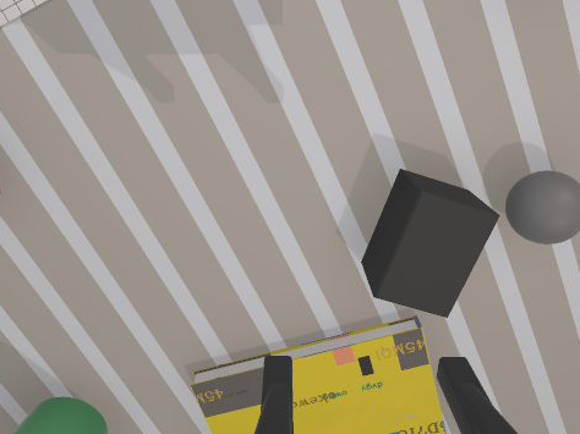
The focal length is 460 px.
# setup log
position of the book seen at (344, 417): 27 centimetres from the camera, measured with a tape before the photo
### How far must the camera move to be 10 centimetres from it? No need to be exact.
17 centimetres

